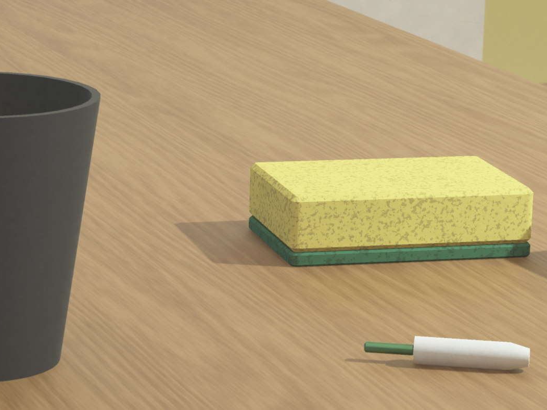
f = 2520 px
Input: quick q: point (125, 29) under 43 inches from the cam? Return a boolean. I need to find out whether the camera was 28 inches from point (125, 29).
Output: false
